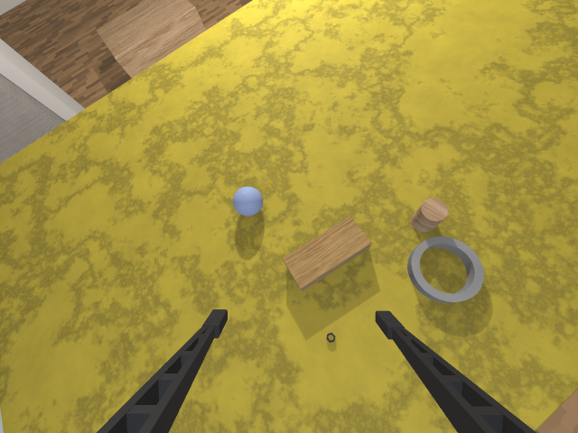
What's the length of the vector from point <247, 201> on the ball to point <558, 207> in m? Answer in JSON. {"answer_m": 0.518}
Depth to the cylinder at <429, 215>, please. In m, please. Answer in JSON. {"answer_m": 0.38}
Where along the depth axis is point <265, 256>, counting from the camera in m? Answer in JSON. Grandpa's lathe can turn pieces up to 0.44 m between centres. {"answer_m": 0.457}
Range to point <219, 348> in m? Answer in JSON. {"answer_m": 0.412}
